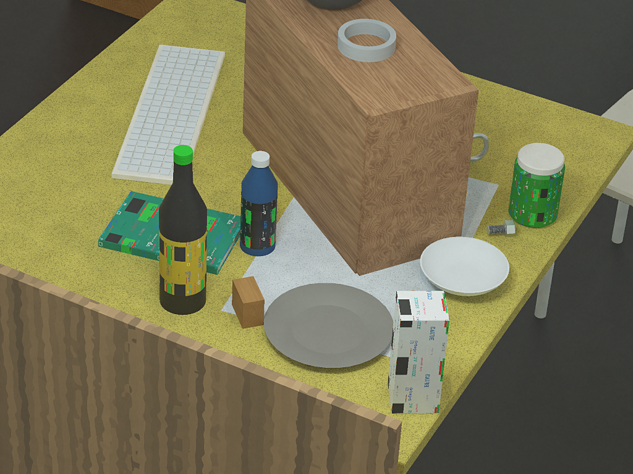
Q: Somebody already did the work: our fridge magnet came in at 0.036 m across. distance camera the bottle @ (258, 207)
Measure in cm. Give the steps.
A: Real size ~ 5.9 cm
Opposite edges: (241, 203), (276, 204)
Size in the image = sqrt((276 - 241)**2 + (204 - 203)**2) = 35 px
Focal length ~ 1860 px
Distance = focal length * real size / size in the image = 1860 * 5.9 / 35 = 313.5 cm
